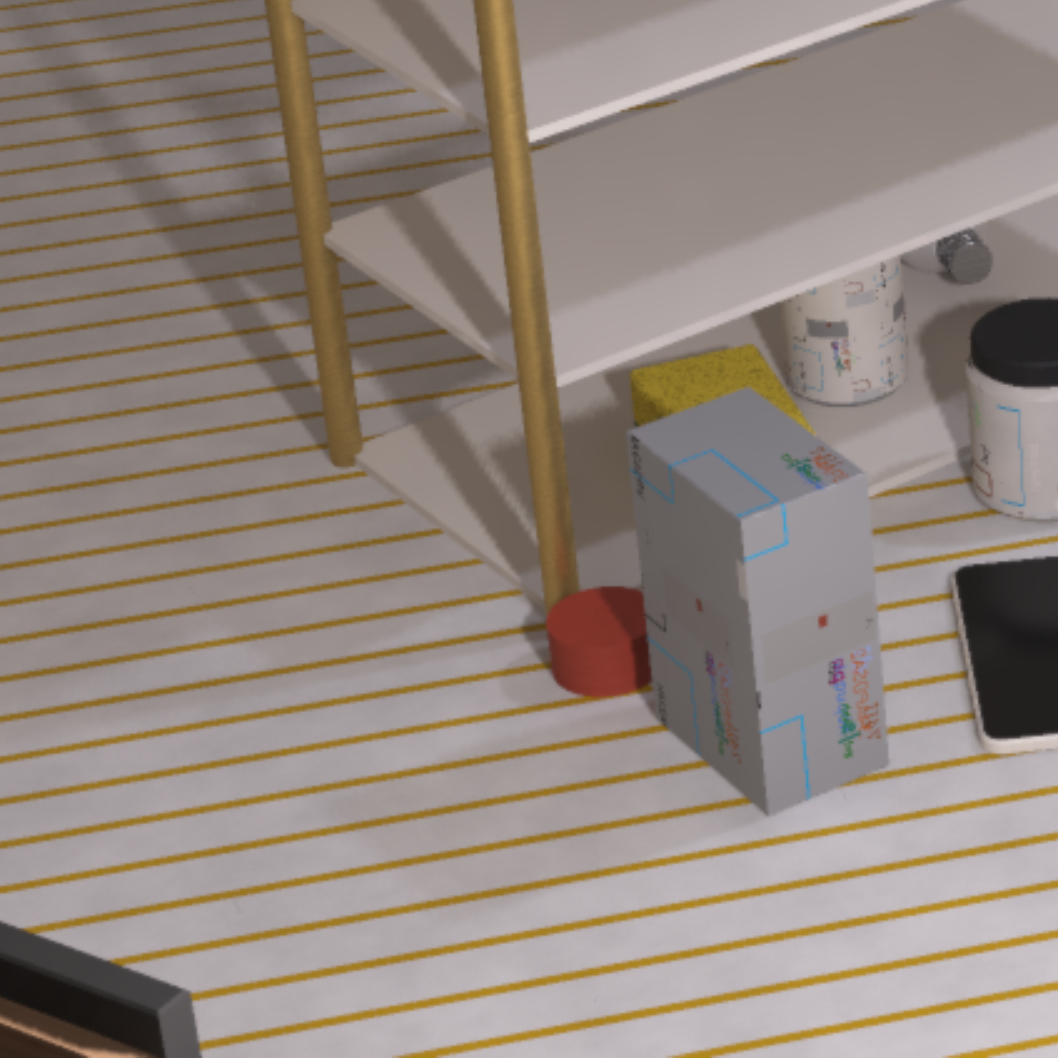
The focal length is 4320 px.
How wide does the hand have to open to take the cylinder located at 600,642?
0.05 m.
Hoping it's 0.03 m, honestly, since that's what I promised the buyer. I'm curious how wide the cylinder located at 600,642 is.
0.05 m.
